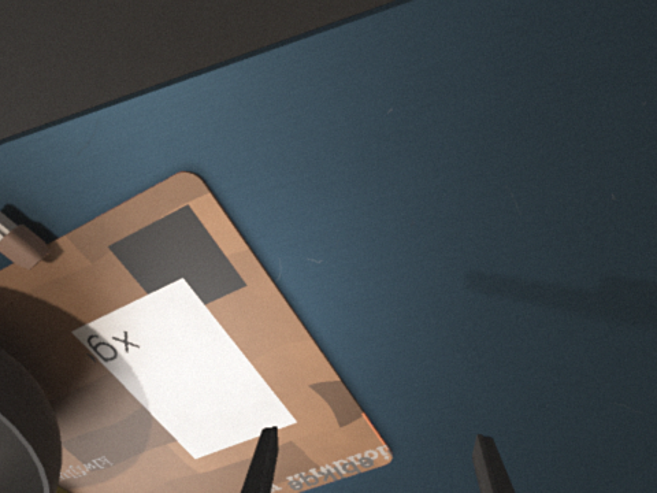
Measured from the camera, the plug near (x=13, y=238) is 0.249 metres away.
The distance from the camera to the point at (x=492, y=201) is 0.238 metres.
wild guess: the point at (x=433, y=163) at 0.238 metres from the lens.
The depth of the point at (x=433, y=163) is 0.231 metres.
